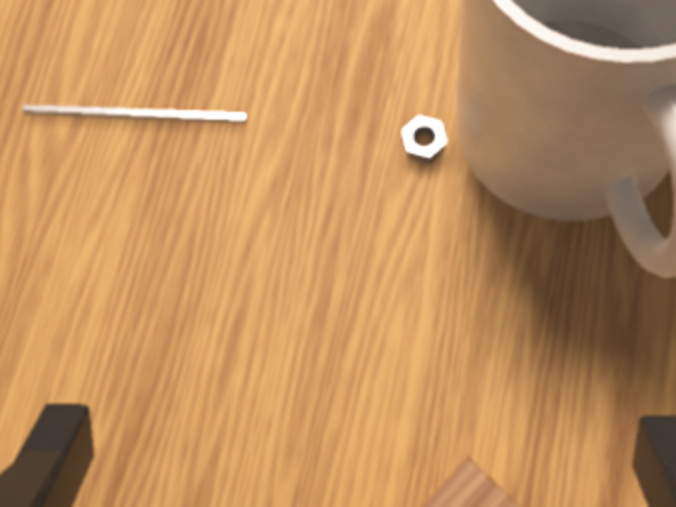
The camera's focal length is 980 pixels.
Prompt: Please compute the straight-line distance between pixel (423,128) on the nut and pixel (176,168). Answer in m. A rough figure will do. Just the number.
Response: 0.08

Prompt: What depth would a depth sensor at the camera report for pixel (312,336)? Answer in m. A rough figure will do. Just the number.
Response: 0.31

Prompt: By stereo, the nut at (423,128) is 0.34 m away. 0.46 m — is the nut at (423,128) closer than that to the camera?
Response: yes

